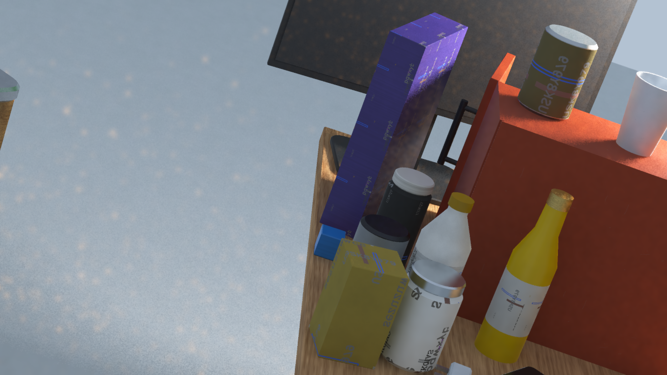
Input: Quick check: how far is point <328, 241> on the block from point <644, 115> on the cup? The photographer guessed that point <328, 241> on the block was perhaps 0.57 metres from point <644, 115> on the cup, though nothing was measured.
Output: Going straight from point <328, 241> on the block to point <644, 115> on the cup covers 0.45 metres.
